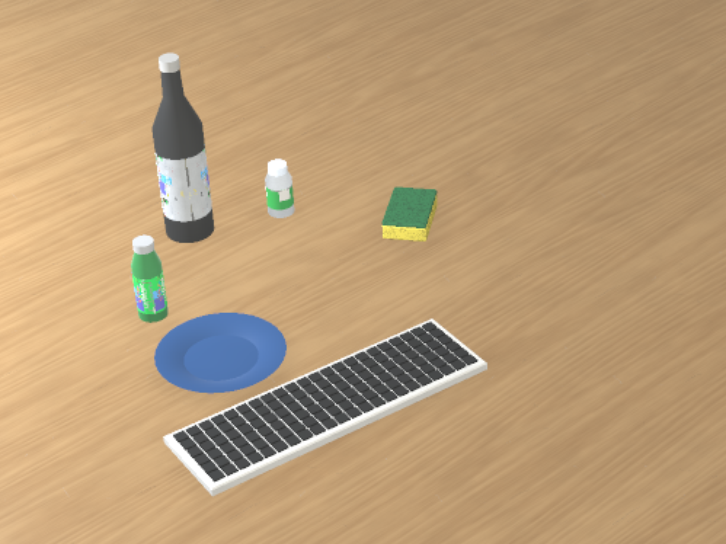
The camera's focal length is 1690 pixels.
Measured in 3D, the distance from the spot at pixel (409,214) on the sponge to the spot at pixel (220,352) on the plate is 0.41 m.
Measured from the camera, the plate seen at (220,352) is 2.38 m away.
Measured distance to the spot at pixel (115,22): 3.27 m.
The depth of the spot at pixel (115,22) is 3.27 m.
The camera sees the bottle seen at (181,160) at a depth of 2.54 m.
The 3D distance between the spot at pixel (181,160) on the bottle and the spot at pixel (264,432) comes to 0.52 m.
